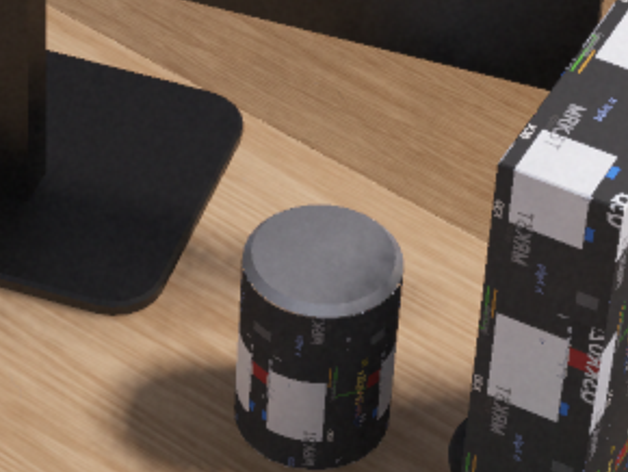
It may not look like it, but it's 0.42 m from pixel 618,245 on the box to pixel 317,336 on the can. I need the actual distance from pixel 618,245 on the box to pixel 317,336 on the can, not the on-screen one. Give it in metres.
0.42 m
